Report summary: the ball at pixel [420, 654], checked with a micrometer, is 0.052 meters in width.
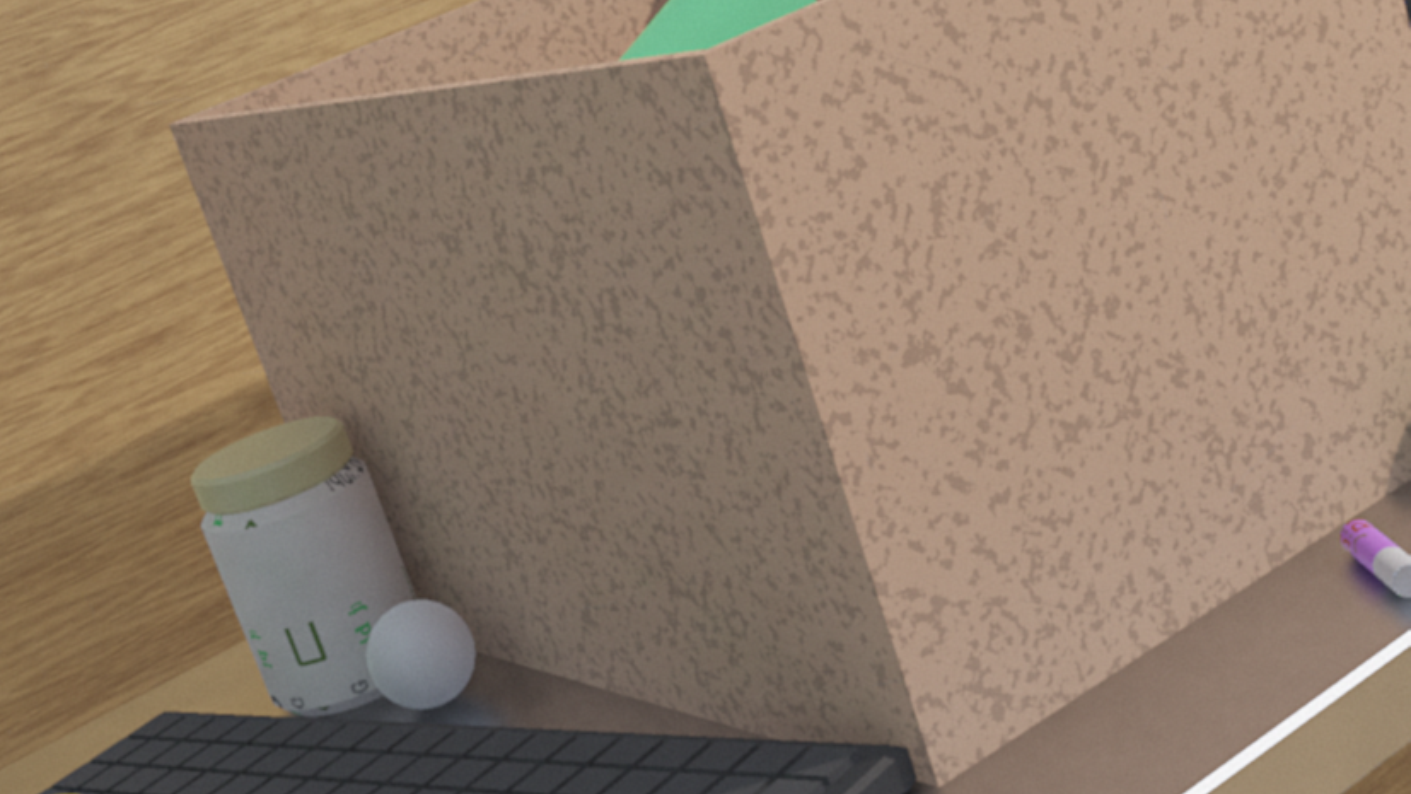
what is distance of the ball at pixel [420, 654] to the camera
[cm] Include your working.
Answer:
Physical span ≈ 5.2 cm (as stated)
Opposite edges: (367, 653), (473, 653)
Apparent span = 473 - 367 = 106 px
Focal length ≈ 2370 px
Depth = focal length × physical span / apparent span = 2370 × 5.2 / 106 = 116.3 cm
